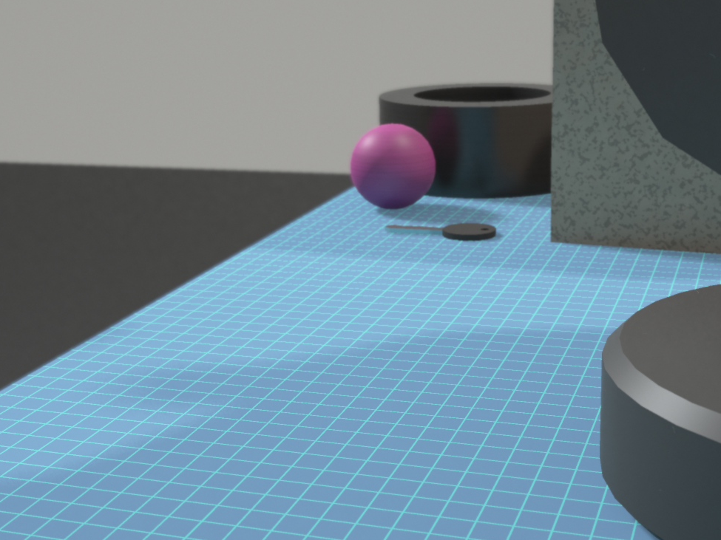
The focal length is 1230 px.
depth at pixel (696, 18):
24.1 centimeters
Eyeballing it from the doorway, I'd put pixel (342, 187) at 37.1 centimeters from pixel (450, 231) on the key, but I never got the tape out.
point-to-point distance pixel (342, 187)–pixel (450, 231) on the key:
466.9 centimeters
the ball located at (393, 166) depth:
59.5 centimeters
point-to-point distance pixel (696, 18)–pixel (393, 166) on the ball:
35.7 centimeters
